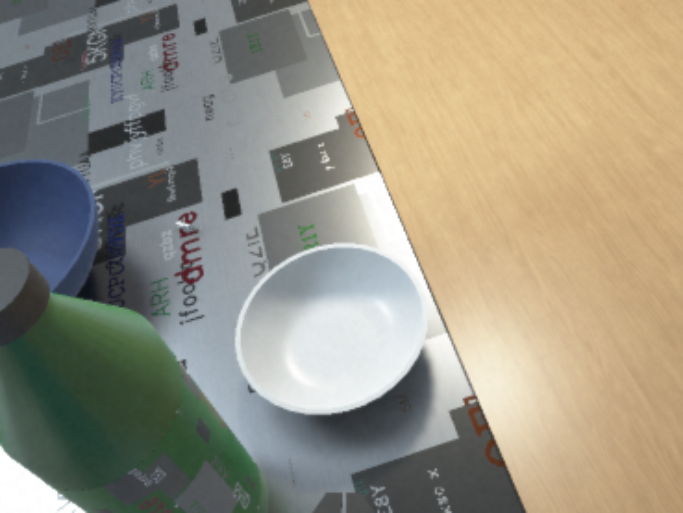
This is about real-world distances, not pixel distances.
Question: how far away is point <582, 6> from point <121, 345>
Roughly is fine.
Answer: 181 cm

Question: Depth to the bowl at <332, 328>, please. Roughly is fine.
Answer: 42 cm

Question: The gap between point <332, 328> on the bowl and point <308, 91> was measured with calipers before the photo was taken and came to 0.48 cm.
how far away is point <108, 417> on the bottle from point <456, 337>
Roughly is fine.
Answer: 103 cm

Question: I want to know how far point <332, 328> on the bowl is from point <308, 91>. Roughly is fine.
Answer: I think there's been a mix-up: it looks like 25 cm, not 0.48 cm.

